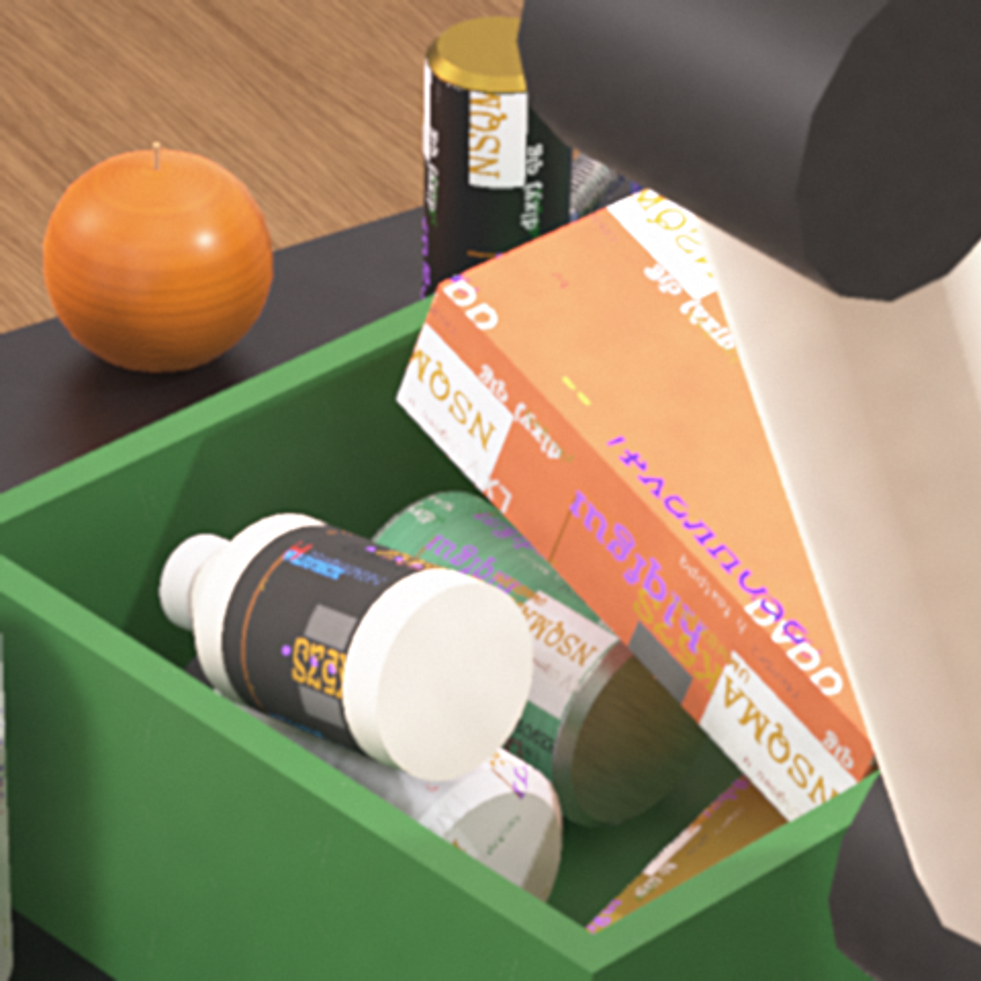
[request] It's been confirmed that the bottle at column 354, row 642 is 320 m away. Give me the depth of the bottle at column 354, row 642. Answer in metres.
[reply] 320 m can't be right. It looks like about 1.66 m.
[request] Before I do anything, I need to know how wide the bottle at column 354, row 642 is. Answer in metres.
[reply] approx. 0.06 m
